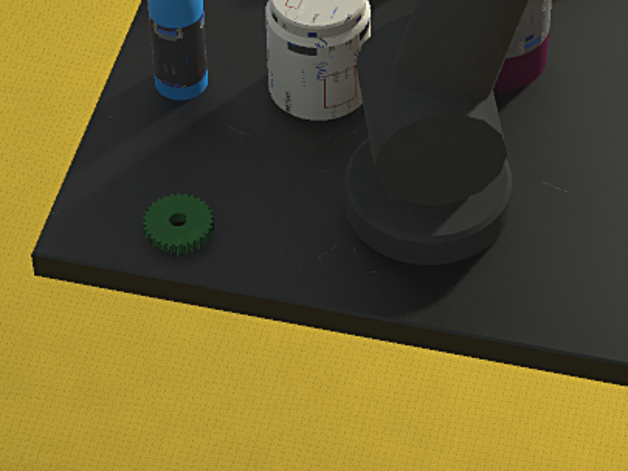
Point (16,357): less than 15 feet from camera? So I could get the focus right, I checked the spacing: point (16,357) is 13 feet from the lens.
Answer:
yes
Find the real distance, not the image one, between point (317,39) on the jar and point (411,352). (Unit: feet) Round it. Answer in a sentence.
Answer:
It comes to 4 feet.
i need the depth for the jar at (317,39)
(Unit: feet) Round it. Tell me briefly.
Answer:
9 feet.
